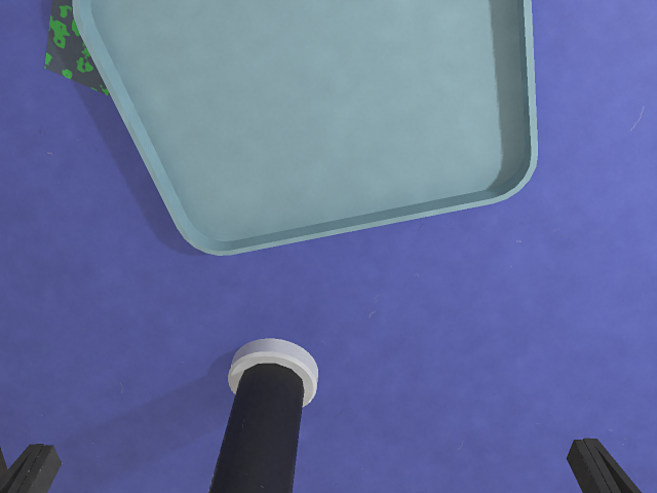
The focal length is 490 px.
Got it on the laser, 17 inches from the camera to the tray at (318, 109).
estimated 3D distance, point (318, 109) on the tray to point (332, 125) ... 0.7 inches
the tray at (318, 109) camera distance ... 17 inches
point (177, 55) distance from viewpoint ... 16.3 inches
